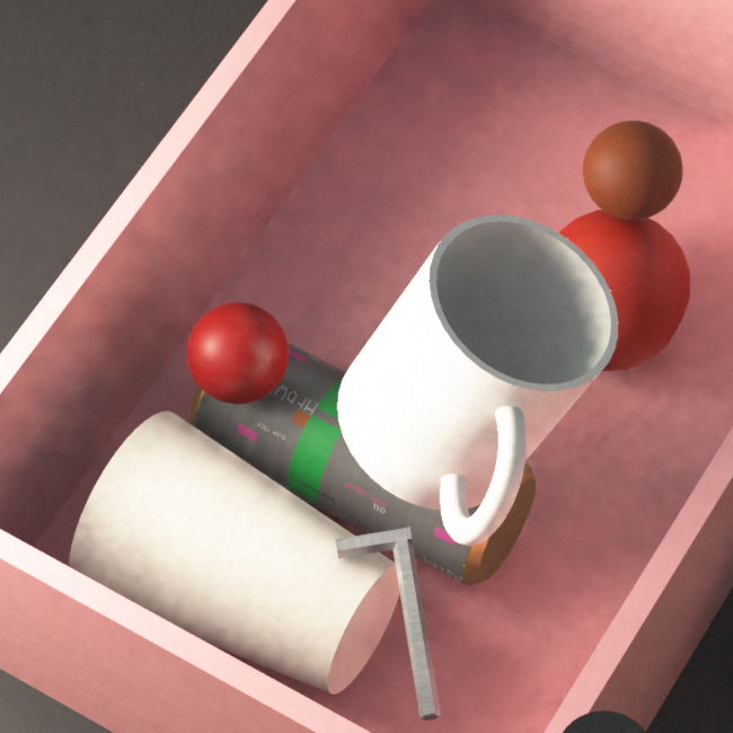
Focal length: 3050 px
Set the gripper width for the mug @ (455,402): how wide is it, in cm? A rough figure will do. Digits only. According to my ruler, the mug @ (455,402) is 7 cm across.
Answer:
7
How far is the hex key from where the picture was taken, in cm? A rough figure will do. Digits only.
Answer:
108
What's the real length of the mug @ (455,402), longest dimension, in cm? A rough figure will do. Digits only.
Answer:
11
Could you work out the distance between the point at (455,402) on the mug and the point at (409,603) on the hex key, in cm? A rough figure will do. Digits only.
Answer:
8
